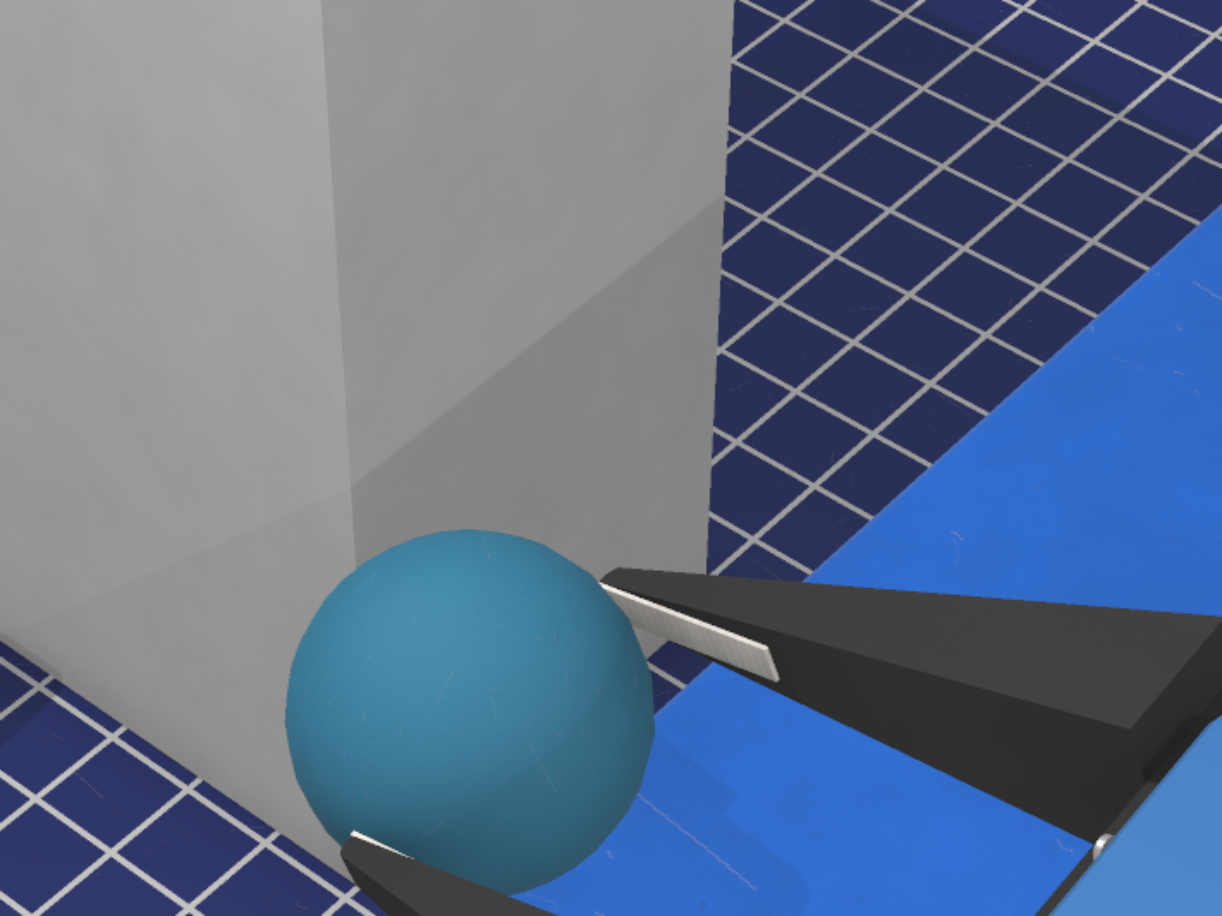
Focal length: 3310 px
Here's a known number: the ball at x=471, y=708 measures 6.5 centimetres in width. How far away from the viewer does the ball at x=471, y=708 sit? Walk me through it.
Actual size = 6.5 cm, as given
Endpoints: (297, 652), (648, 755)
Size in pixels = √((648 - 297)² + (755 - 652)²) = 366 px
Depth = focal length · actual size / size in pixels = 3310 · 6.5 / 366 = 58.8 cm
